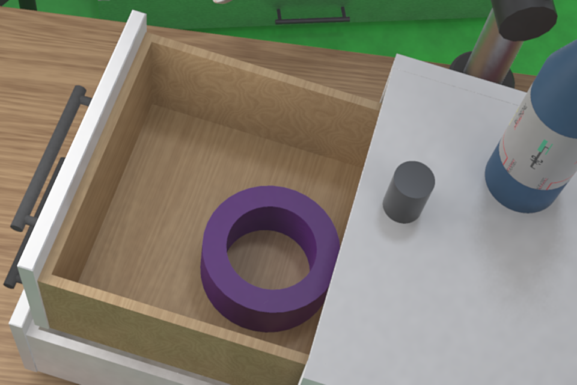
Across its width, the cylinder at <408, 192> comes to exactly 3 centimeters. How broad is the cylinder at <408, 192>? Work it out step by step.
Actual size = 3.0 cm, as given
There's nothing to calculate: the width is 3.0 cm.
